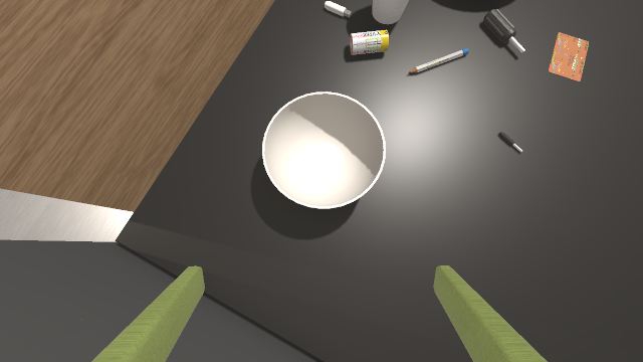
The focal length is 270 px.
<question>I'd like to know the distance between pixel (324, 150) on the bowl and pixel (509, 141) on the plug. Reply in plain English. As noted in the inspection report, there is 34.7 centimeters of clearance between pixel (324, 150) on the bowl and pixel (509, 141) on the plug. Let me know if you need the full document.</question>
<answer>I get 34.7 centimeters.</answer>
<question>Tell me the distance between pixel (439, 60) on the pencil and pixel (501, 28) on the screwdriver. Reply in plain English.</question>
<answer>It comes to 14.1 centimeters.</answer>
